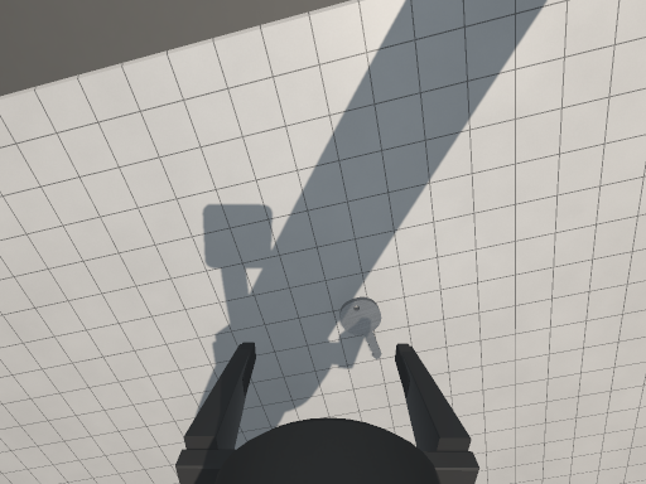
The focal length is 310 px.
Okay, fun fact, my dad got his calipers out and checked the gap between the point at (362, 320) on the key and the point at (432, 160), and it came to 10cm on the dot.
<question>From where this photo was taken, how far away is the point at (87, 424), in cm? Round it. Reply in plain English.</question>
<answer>23cm.</answer>
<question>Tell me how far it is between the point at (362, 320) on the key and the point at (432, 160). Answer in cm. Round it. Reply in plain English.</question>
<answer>It's 10cm, as stated.</answer>
